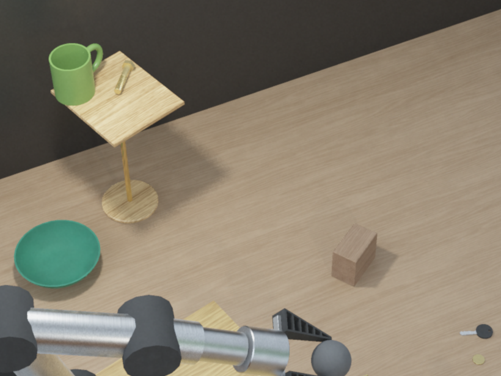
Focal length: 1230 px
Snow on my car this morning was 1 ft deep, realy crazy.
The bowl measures 0.5 ft across.
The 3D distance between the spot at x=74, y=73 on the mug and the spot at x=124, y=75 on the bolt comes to 0.4 ft.
